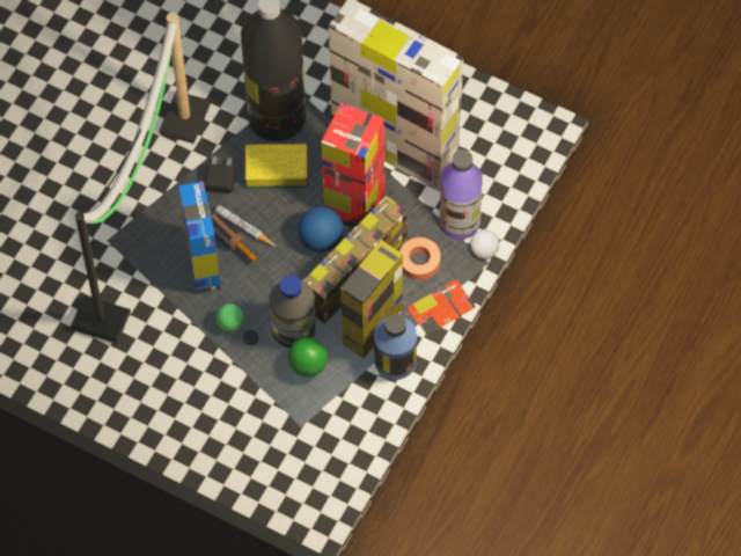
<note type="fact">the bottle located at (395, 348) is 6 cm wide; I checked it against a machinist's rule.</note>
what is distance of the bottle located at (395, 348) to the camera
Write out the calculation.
Physical span ~ 6.0 cm (your figure)
Endpoints: (374, 346), (416, 346)
Apparent span = 416 - 374 = 42 px
Focal length ~ 2880 px
Distance from the camera = focal length * physical span / apparent span = 2880 * 6.0 / 42 = 411.4 cm
